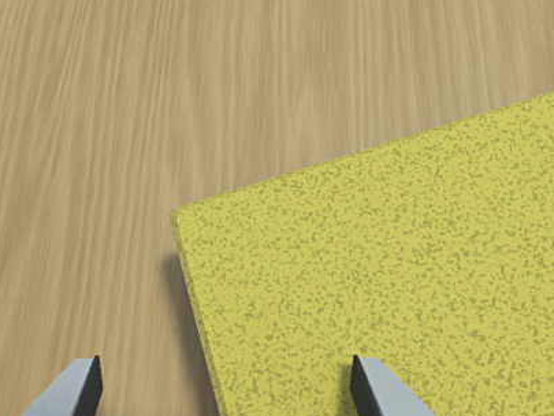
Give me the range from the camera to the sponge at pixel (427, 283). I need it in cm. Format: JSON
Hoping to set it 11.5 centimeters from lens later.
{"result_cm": 12.5}
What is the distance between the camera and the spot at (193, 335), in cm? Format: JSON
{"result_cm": 15.3}
